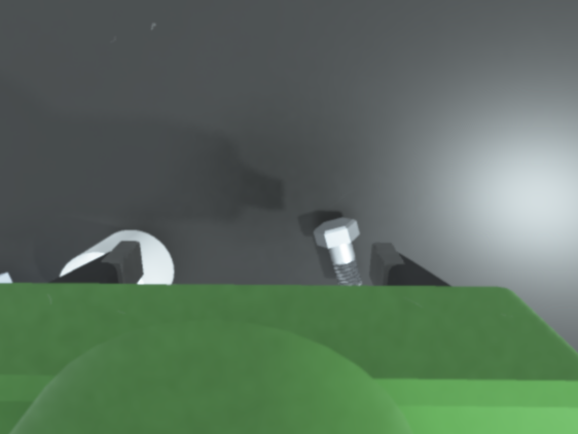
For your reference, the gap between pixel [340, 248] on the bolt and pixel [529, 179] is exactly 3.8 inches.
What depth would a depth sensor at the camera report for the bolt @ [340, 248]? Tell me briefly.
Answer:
It's 7.9 inches away.
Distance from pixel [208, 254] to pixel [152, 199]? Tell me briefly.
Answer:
Straight line: 1.6 inches.
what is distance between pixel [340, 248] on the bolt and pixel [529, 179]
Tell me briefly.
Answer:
From what you told me, 3.8 inches.
